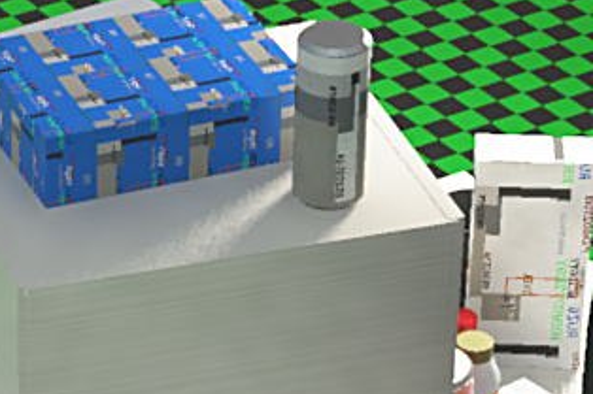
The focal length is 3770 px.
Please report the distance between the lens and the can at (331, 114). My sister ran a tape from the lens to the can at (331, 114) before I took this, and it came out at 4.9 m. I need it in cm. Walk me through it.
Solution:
Depth ~ 490.0 cm, as given
There's nothing to calculate: the depth is 490.0 cm.
